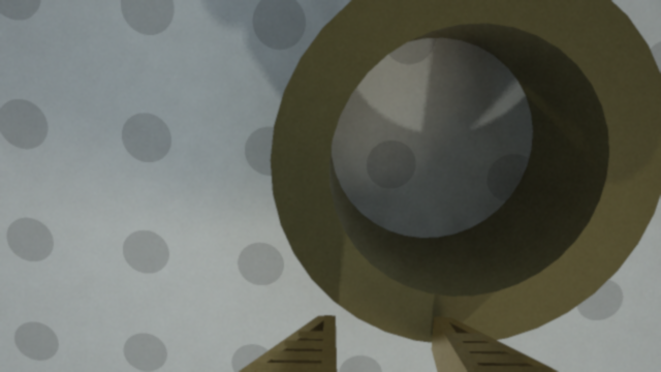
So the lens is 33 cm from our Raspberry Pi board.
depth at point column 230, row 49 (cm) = 16
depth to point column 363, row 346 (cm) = 19
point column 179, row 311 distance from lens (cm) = 19
